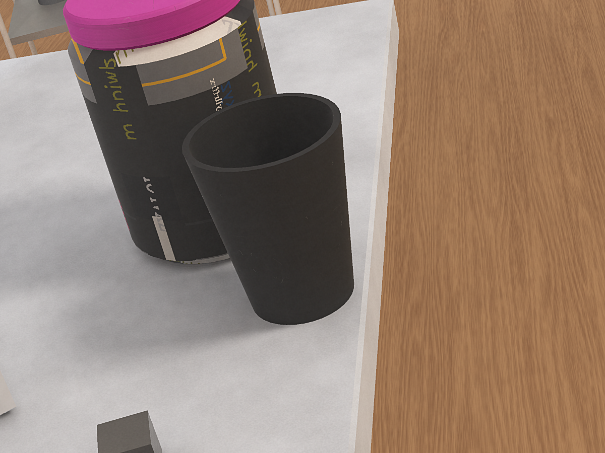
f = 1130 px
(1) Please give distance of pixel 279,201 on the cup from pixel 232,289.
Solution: Roughly 8.7 centimetres
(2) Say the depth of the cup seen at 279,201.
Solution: Roughly 44.3 centimetres
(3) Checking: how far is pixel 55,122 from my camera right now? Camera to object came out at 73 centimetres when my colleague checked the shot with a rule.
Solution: 73 centimetres
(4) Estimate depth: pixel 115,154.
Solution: Roughly 52.1 centimetres
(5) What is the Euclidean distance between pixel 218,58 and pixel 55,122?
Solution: Roughly 26.7 centimetres
